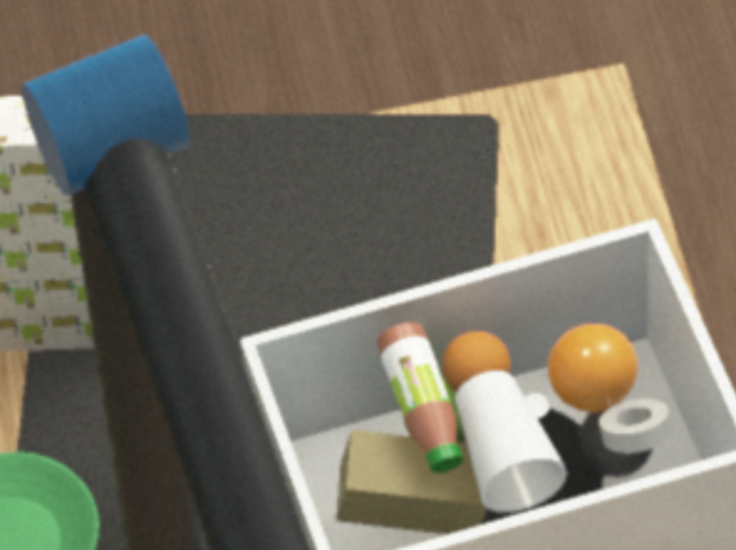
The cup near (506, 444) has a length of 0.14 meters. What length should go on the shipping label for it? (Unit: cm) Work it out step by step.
Actual span ≈ 14.0 cm (as stated)
So the length is 14.0 cm.
